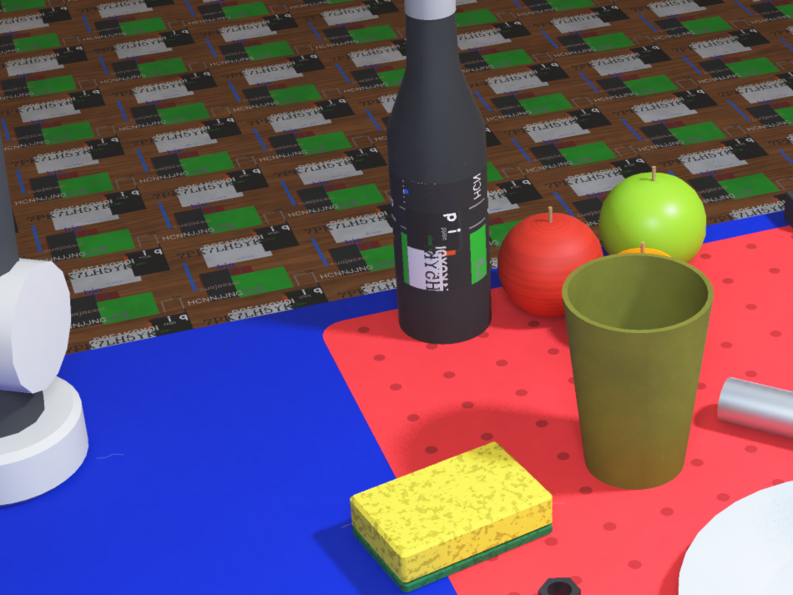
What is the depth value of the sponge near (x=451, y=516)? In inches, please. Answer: 38.8
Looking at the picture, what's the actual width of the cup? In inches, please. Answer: 2.8
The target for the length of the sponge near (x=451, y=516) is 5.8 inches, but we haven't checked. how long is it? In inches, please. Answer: 3.9
